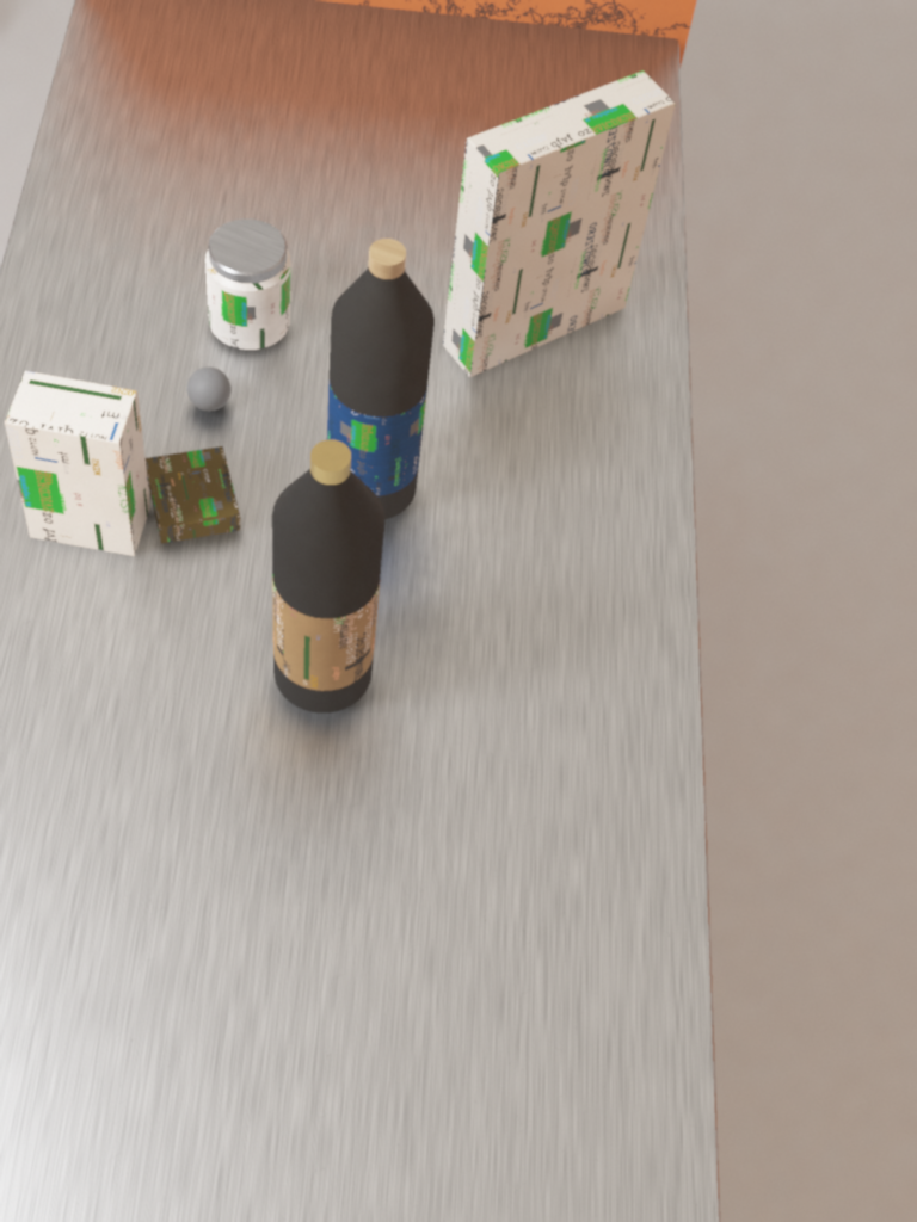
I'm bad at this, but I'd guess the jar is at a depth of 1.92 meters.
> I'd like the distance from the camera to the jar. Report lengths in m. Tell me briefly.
1.6 meters from the camera.
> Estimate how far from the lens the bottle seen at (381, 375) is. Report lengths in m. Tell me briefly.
About 1.4 meters from the camera.
